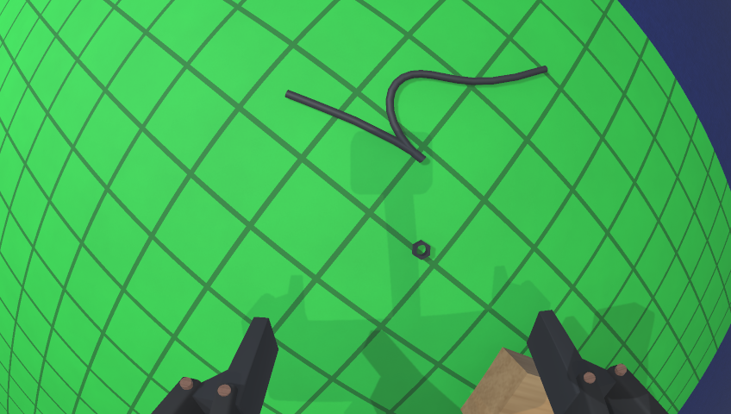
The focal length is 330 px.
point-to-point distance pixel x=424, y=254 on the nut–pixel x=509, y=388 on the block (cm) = 10.2
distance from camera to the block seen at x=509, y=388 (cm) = 16.8
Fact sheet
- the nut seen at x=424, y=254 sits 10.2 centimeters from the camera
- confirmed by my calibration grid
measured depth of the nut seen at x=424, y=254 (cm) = 10.2
